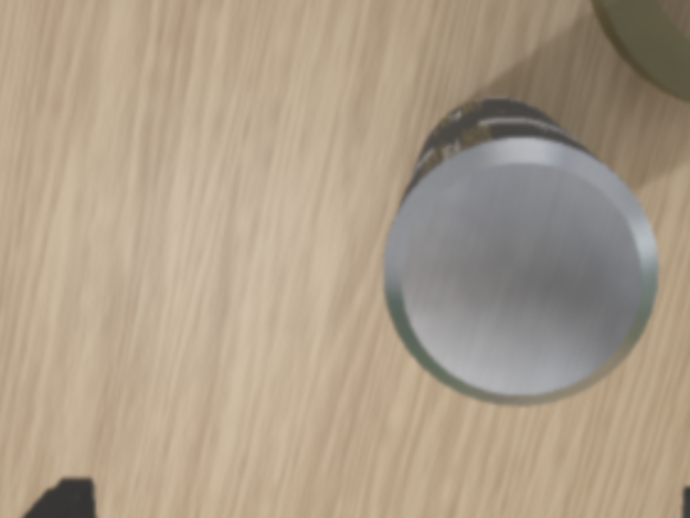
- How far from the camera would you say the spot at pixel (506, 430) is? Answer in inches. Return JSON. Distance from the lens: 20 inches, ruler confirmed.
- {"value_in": 20}
